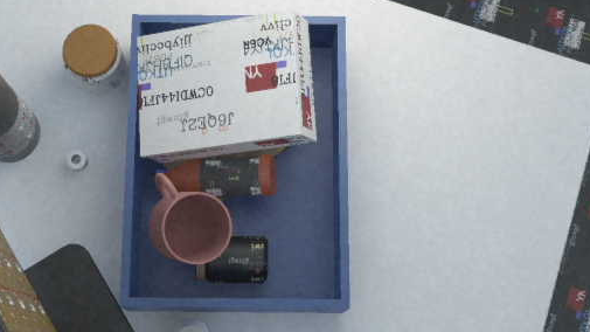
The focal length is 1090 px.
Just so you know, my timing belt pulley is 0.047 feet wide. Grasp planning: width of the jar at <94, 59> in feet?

~0.3 feet.

